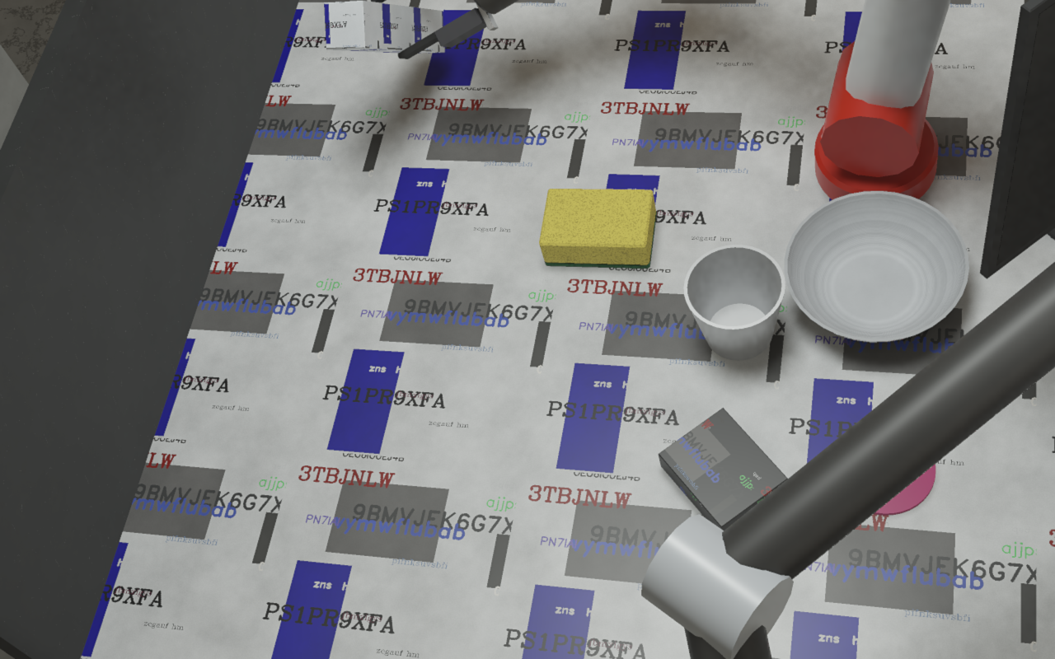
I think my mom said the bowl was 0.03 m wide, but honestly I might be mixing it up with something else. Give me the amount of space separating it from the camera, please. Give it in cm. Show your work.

Physical span ≈ 16.2 cm
Opposite edges: (784, 266), (968, 266)
Span in the image = 968 − 784 = 184 px
Focal length ≈ 1450 px
Distance from the camera = focal length × physical span ÷ span in the image = 1450 × 16.2 ÷ 184 = 127.7 cm
